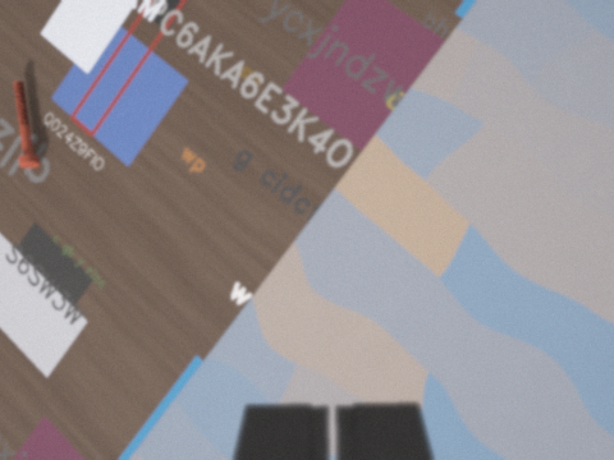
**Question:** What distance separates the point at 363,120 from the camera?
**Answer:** Seen from the camera, the point at 363,120 lies at a depth of 0.182m.

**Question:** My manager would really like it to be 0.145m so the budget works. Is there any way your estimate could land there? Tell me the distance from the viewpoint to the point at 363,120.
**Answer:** The distance from the camera to the point at 363,120 is 0.182m.

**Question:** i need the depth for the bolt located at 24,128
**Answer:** The depth of the bolt located at 24,128 is 0.212m.

